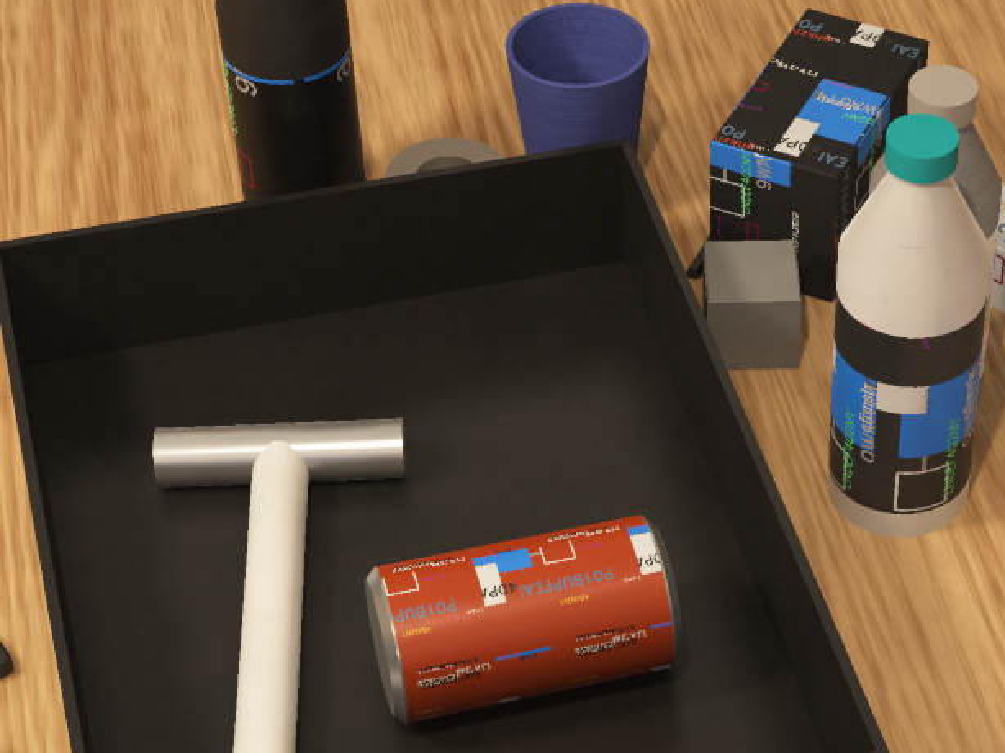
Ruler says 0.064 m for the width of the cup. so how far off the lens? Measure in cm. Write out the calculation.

Physical size ~ 6.4 cm (your figure)
Edges: (511, 78), (645, 78)
Size in pixels = 645 - 511 = 134 px
Focal length ~ 2810 px
Depth = focal length * physical size / size in pixels = 2810 * 6.4 / 134 = 134.2 cm
